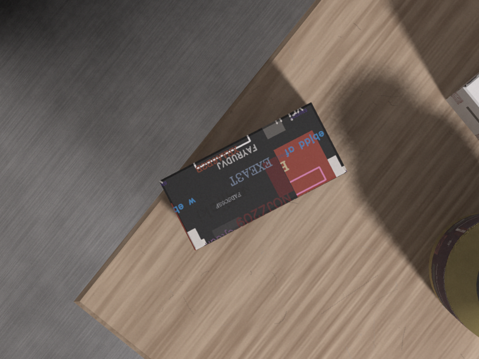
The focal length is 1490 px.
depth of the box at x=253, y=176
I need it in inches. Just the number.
21

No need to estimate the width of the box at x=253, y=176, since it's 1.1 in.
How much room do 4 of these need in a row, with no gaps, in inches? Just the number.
4.4

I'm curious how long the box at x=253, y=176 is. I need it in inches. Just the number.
2.4

